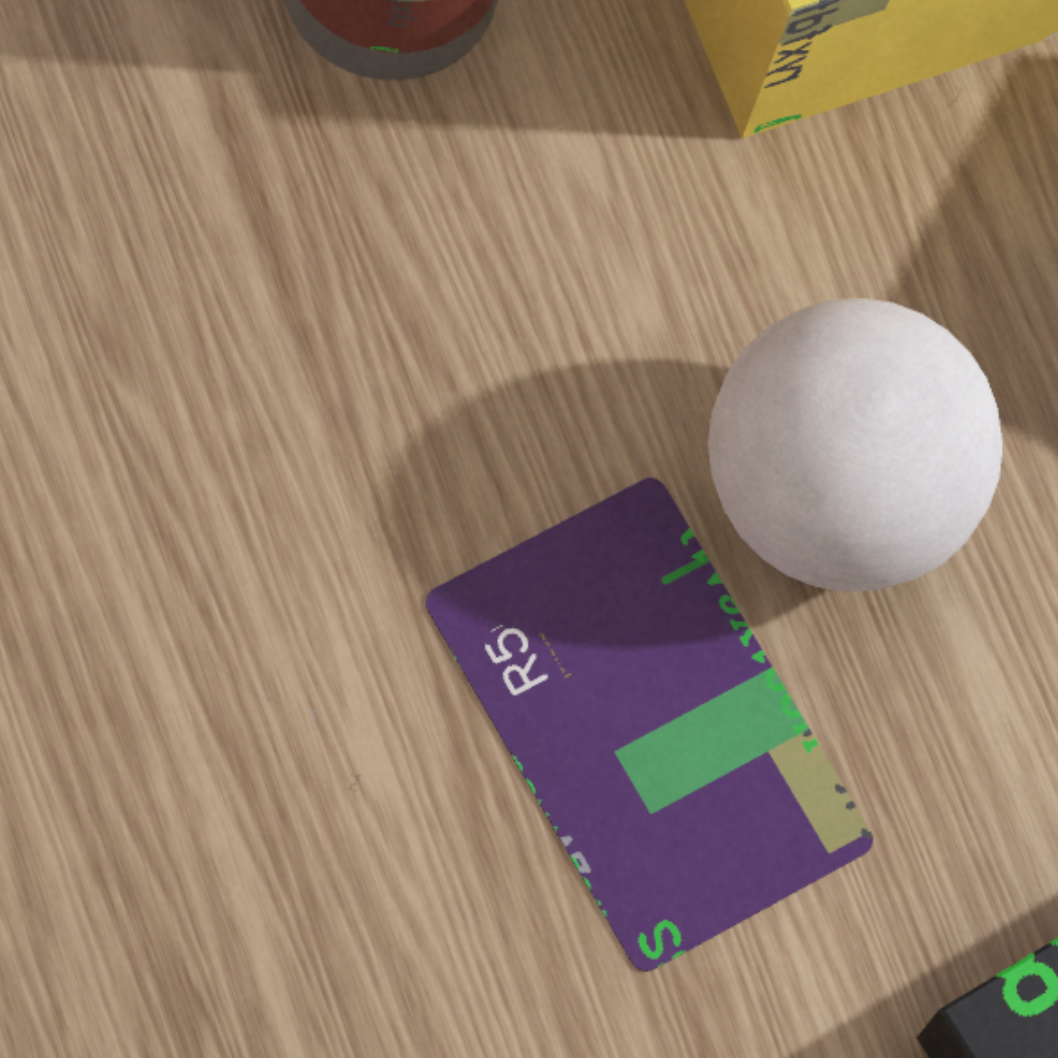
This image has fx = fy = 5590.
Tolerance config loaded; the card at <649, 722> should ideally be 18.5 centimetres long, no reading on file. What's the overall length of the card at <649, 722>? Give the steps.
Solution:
Distance ≈ 108.6 cm
Edges: (541, 535), (759, 911)
Apparent size = √((759 − 541)² + (911 − 535)²) = 435 px
Actual size = distance × apparent size ÷ focal length = 108.6 × 435 ÷ 5590 = 8.5 cm
